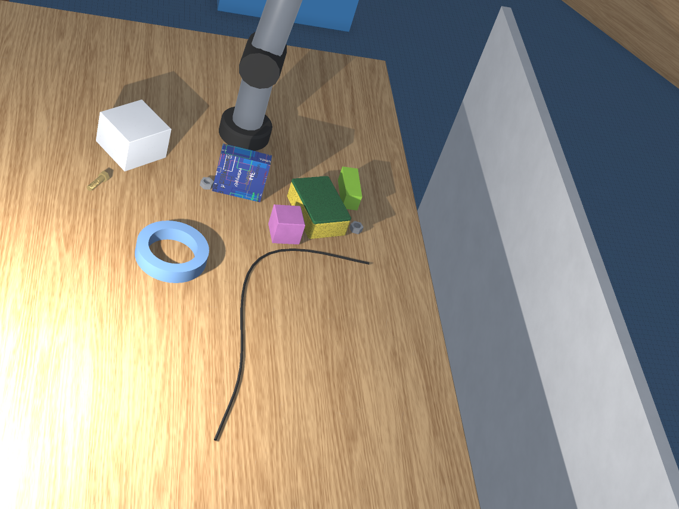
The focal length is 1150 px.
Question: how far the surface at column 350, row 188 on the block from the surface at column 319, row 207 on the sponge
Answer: About 0.09 metres

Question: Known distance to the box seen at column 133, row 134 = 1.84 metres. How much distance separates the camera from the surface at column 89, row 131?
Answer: About 1.92 metres

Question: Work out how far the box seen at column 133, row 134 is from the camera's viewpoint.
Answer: 1.84 metres

